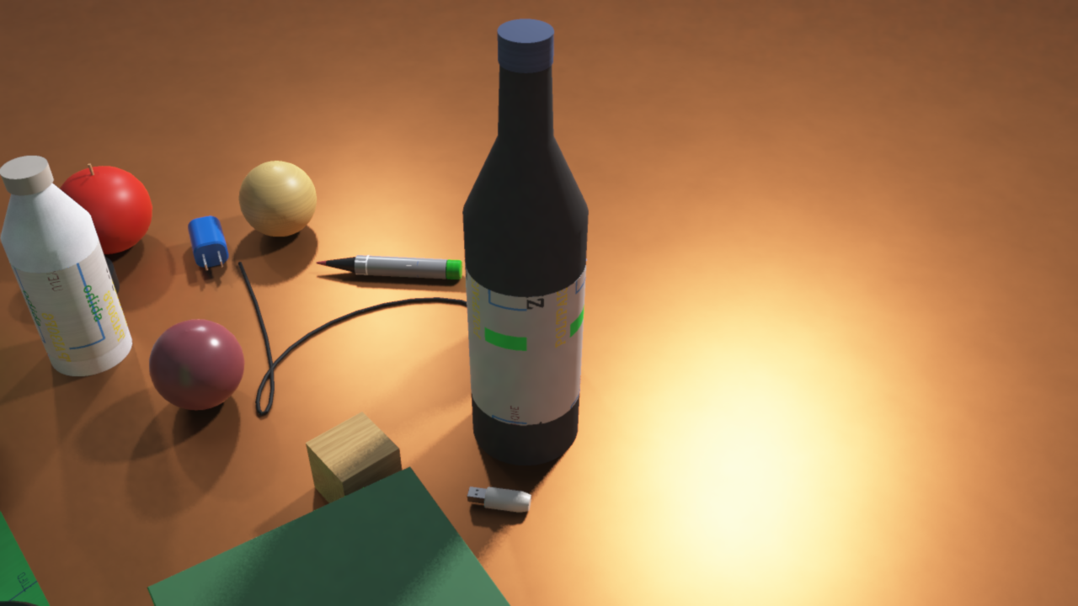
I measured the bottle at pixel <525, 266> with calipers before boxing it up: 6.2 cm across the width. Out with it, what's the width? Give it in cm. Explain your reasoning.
Real span ≈ 6.2 cm (as stated)
There's nothing to calculate: the width is 6.2 cm.
